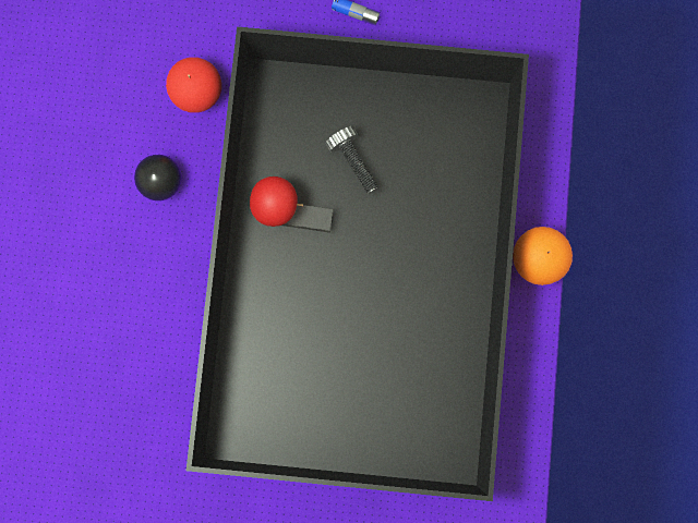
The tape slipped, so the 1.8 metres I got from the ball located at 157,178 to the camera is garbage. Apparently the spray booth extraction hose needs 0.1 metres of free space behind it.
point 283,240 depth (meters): 1.4
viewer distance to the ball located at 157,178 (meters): 1.4
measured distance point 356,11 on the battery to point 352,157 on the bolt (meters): 0.2
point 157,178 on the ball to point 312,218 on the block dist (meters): 0.2
